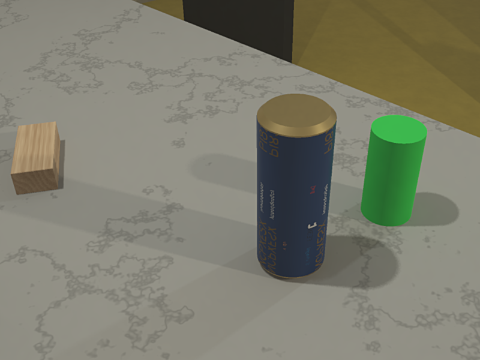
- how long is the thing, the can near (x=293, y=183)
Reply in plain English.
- The true length of the can near (x=293, y=183), not its pixel size, is 0.138 m.
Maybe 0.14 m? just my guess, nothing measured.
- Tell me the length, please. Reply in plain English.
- The overall length of the can near (x=293, y=183) works out to 0.138 m.
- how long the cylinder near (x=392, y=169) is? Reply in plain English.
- The overall length of the cylinder near (x=392, y=169) works out to 0.092 m.
